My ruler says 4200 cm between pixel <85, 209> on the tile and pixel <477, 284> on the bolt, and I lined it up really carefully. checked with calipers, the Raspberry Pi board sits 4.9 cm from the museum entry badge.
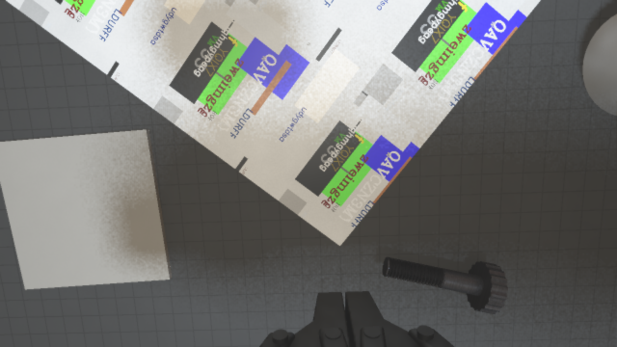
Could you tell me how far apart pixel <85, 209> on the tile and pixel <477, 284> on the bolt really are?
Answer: Roughly 20 cm. The 4200 cm figure must have the wrong number or unit.
